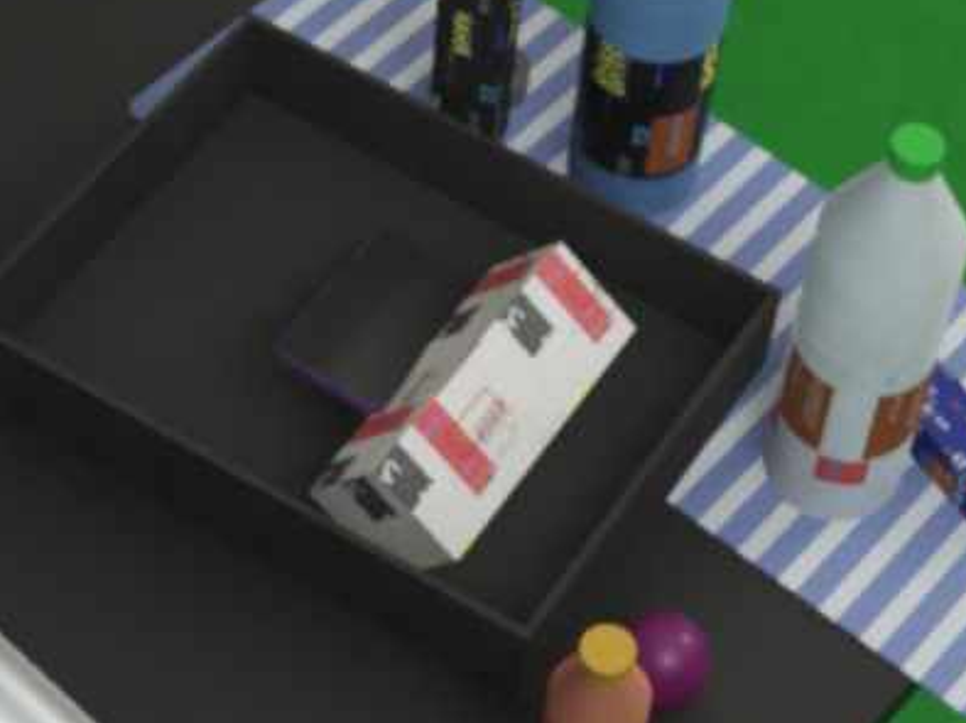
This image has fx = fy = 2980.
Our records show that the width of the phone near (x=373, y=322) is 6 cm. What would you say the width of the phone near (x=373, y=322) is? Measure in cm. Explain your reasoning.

Physical size ≈ 6.0 cm, as given
There's nothing to calculate: the width is 6.0 cm.
